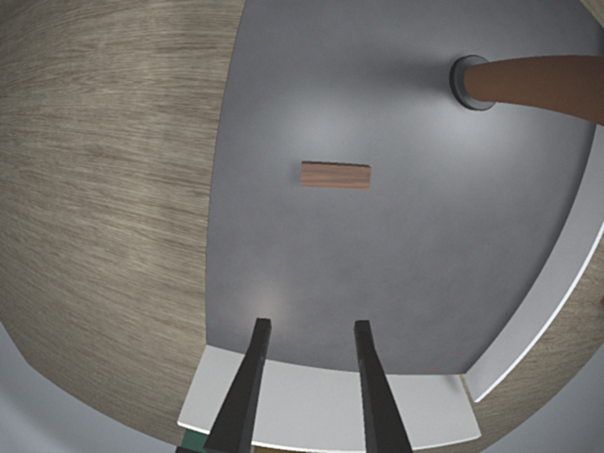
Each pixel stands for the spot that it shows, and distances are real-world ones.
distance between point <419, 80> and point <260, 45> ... 236 mm
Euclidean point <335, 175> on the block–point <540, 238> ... 488 mm
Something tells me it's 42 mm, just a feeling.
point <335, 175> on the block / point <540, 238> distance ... 488 mm
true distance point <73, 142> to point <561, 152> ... 1845 mm
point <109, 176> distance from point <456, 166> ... 1370 mm
